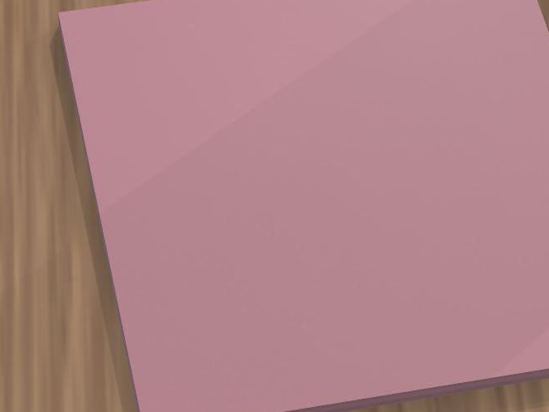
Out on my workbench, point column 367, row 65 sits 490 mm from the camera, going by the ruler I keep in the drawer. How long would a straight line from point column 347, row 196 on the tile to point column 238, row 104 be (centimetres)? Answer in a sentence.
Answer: I get 3.6 cm.
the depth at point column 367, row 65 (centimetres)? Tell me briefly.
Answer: Depth: 49 cm.
